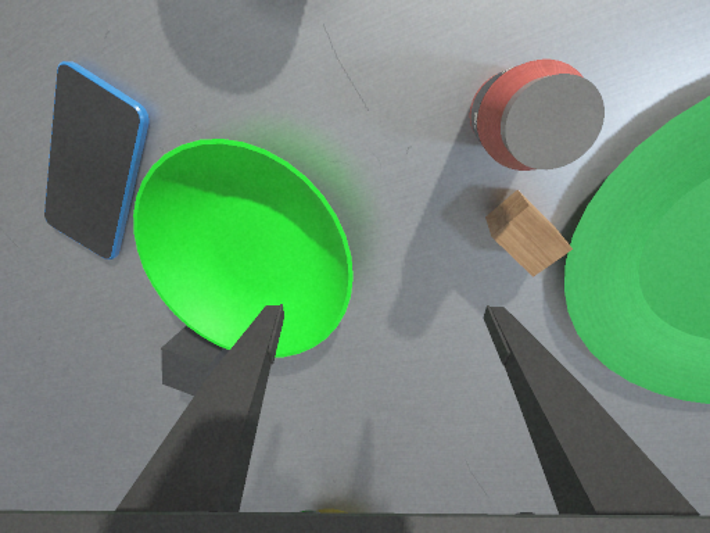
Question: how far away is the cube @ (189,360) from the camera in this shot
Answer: approx. 302 mm

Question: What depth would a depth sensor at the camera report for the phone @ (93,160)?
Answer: approx. 281 mm

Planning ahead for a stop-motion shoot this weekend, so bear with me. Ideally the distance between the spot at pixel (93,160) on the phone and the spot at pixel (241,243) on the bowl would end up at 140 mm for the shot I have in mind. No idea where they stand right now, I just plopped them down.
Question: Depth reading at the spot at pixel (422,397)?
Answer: approx. 319 mm

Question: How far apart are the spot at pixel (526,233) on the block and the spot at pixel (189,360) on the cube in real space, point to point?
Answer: approx. 274 mm

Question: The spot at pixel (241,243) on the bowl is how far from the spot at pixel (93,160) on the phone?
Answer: approx. 132 mm

